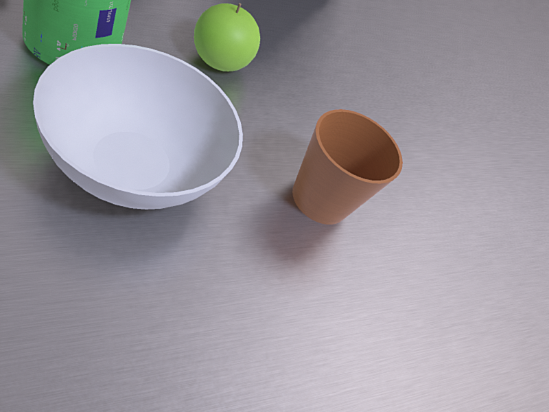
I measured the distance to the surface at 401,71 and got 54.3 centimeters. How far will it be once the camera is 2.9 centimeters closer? 51.4 centimeters
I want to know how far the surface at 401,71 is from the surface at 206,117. 25.9 centimeters
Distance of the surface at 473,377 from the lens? 35.1 centimeters
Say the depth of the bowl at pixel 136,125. 36.5 centimeters
